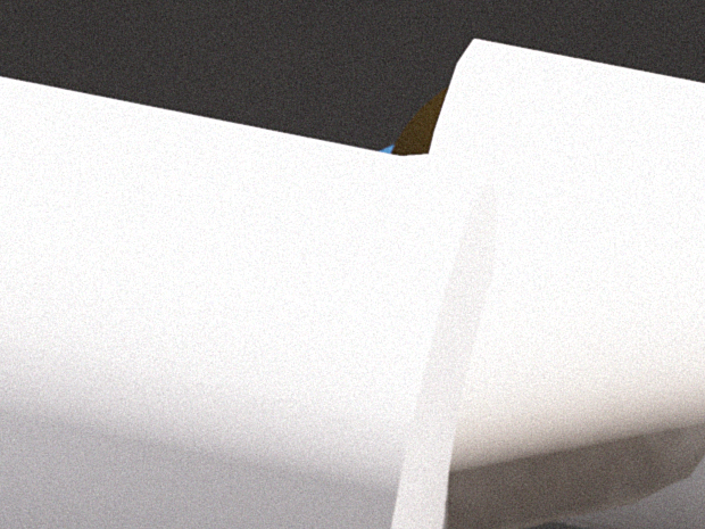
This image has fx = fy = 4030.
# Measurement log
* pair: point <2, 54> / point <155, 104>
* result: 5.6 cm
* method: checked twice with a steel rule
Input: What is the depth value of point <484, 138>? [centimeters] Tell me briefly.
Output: The camera sees point <484, 138> at a depth of 70.7 cm.
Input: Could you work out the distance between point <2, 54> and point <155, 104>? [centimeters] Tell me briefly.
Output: The Euclidean distance from point <2, 54> to point <155, 104> measures 5.6 cm.
